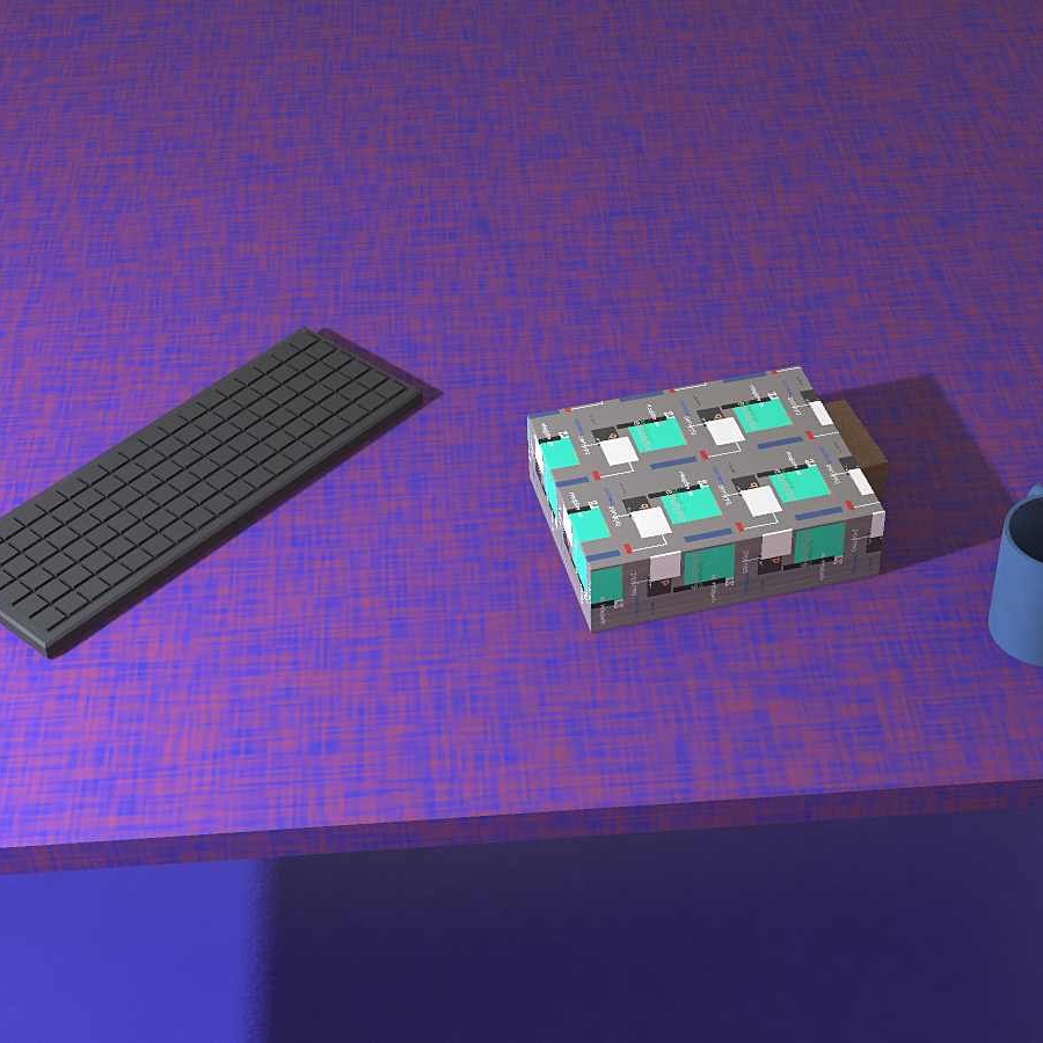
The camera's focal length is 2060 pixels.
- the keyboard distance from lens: 4.8 ft.
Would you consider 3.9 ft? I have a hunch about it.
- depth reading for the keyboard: 4.8 ft.
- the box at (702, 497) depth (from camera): 4.6 ft.
